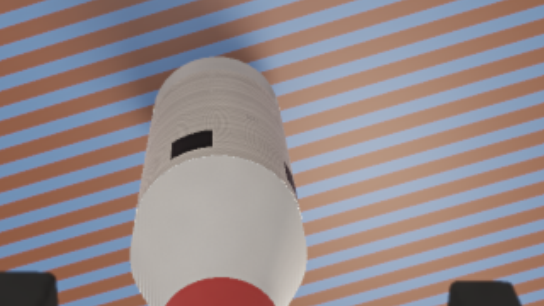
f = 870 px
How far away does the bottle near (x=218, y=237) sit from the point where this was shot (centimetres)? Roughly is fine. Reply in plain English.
In camera coordinates, the bottle near (x=218, y=237) has a depth of 22 centimetres.

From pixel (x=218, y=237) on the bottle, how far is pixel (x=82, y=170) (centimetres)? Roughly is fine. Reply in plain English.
Between pixel (x=218, y=237) on the bottle and pixel (x=82, y=170), the distance is 14 centimetres.

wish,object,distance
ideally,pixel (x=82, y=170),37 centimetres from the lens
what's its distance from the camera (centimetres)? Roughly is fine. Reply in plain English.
The depth of pixel (x=82, y=170) is 34 centimetres.

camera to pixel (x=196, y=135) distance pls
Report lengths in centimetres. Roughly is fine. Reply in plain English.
Seen from the camera, pixel (x=196, y=135) lies at a depth of 26 centimetres.

